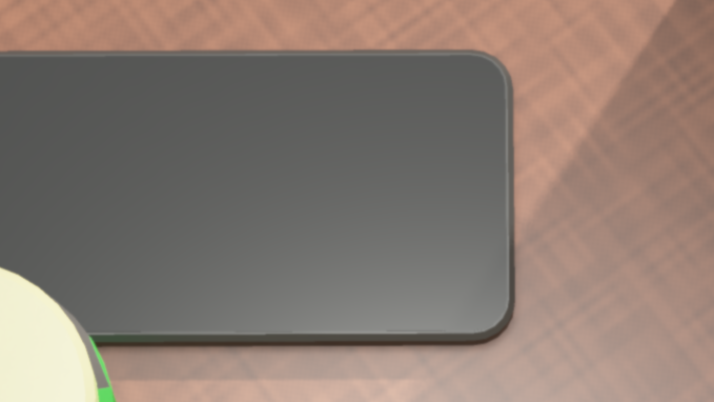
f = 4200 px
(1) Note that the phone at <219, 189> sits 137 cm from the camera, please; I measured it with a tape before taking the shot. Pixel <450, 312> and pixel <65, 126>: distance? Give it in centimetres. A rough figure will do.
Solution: 14 cm
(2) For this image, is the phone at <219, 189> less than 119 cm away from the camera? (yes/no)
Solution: no
